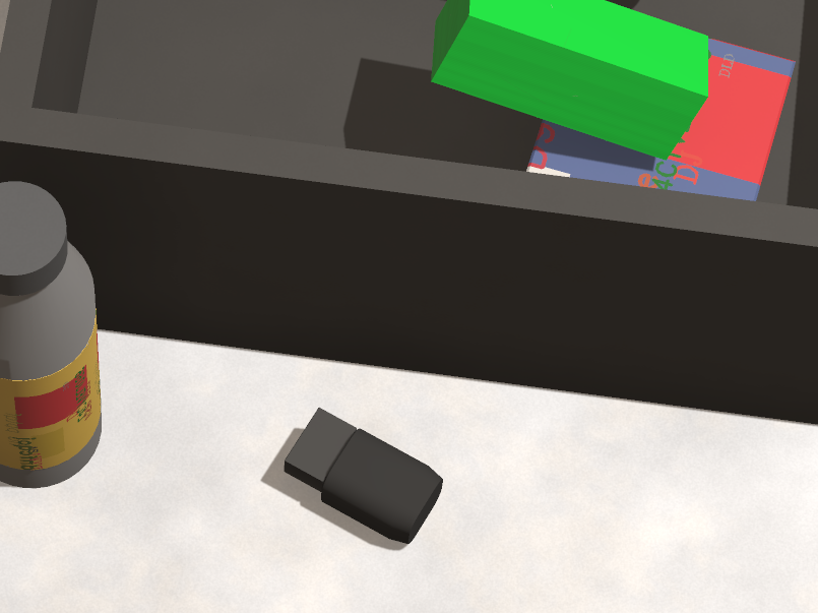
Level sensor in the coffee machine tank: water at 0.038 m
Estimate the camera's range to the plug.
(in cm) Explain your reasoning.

Real size ≈ 4.8 cm
Opposite edges: (296, 440), (429, 513)
Size in pixels = √((429 - 296)² + (513 - 440)²) = 152 px
Focal length ≈ 3470 px
Depth = focal length · real size / size in pixels = 3470 · 4.8 / 152 = 109.6 cm
